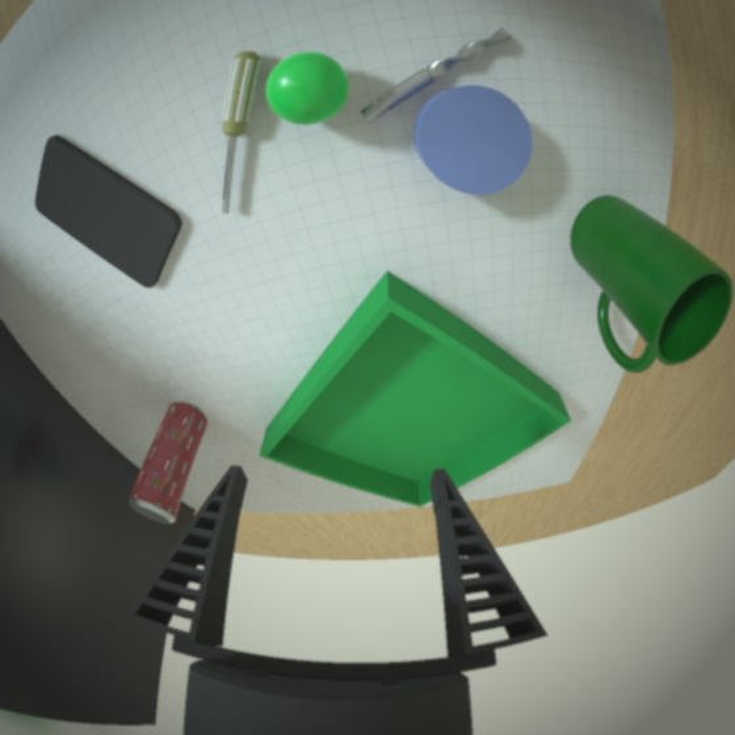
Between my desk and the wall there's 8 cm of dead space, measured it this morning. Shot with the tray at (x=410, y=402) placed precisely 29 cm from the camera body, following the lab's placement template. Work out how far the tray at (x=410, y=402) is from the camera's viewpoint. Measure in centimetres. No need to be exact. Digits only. 29
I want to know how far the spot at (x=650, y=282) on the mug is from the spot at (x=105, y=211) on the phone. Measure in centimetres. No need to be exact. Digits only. 32
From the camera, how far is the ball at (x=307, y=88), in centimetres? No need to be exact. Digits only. 10
